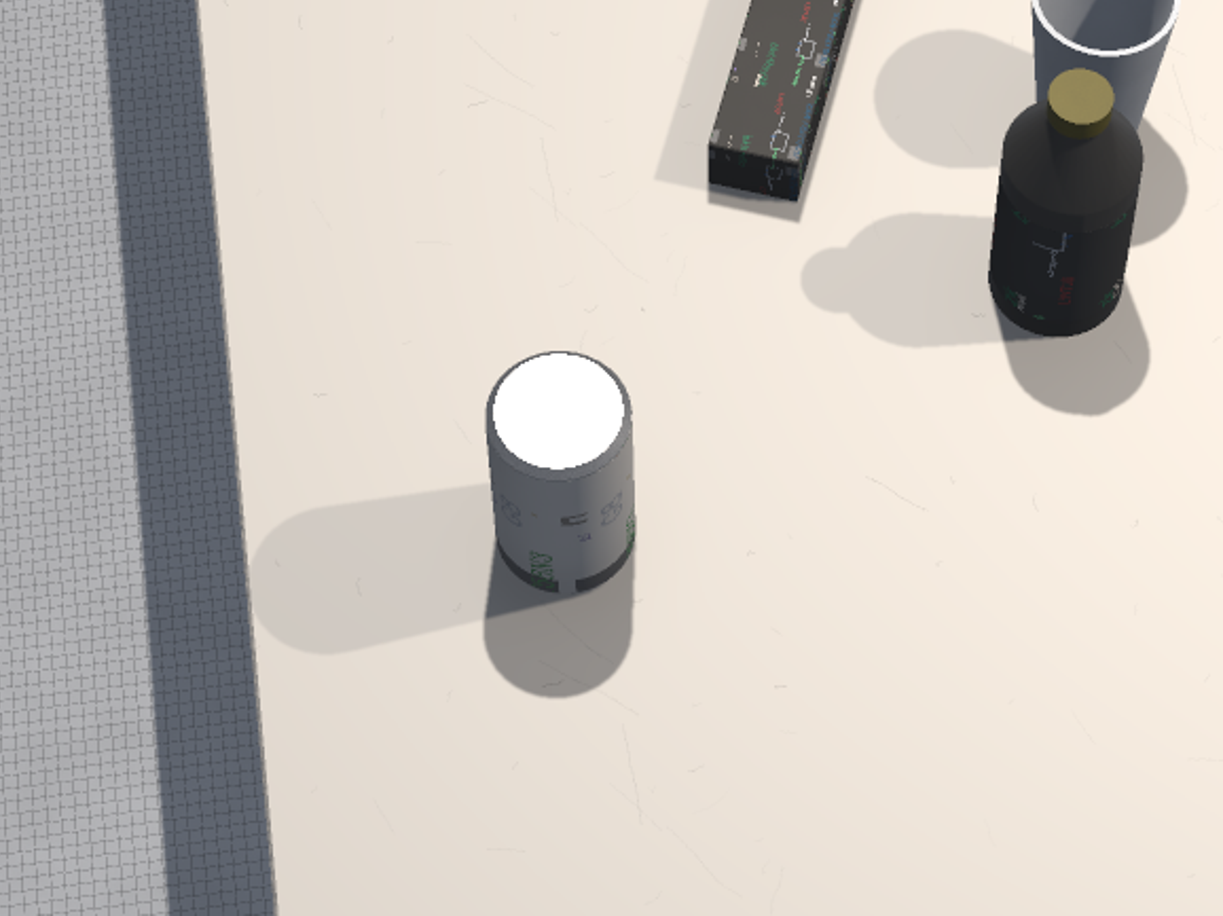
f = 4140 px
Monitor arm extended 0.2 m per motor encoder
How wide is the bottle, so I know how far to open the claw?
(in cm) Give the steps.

Distance ≈ 192.7 cm
Edge pixels: (997, 194), (1135, 211)
Size in the image = √((1135 − 997)² + (211 − 194)²) = 139 px
True size = distance × size in the image / focal length = 192.7 × 139 / 4140 = 6.5 cm
